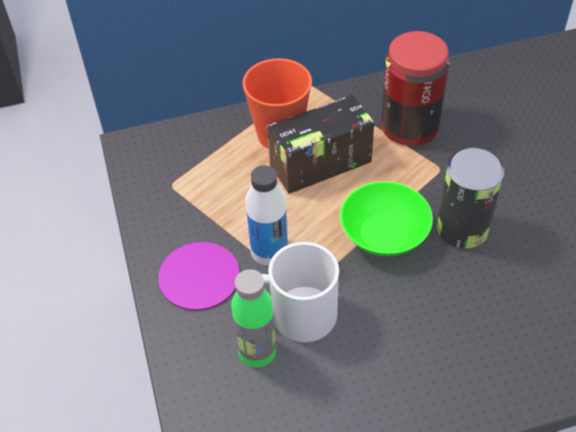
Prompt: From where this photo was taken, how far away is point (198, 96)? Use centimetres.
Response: 167.9 cm

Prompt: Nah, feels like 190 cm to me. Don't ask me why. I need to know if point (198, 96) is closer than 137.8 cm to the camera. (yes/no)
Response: no

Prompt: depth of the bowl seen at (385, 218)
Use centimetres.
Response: 109.6 cm

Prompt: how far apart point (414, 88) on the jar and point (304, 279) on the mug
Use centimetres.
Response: 28.9 cm

